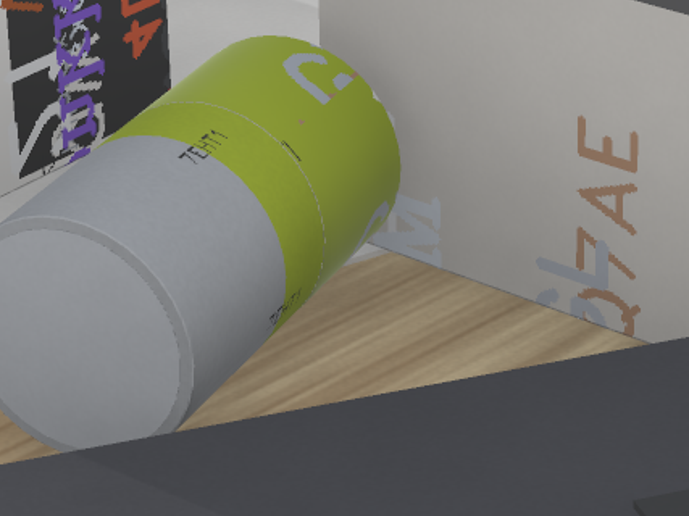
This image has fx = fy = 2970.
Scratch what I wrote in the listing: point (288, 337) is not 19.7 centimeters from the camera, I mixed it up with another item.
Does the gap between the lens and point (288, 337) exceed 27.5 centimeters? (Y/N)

Y.

